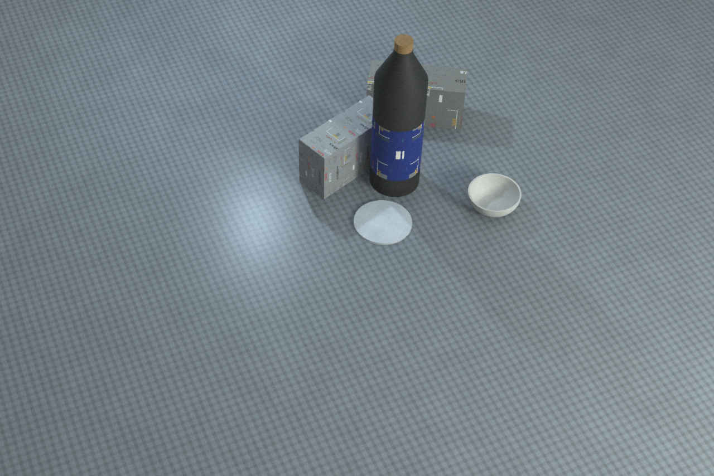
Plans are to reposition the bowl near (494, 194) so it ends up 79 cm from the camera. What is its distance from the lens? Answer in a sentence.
The scene depth at the bowl near (494, 194) is 211 cm.
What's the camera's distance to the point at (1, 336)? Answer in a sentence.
The scene depth at the point at (1, 336) is 188 cm.
